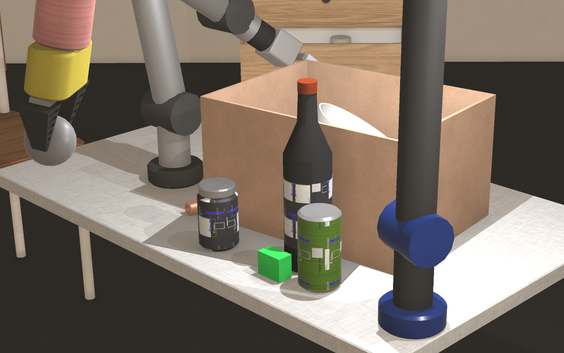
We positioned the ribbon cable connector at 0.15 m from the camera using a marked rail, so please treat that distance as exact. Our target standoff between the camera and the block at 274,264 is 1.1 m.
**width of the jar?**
0.07 m

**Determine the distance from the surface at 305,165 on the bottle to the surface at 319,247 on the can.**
0.13 m

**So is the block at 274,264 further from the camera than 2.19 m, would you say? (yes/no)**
no

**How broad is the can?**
0.06 m

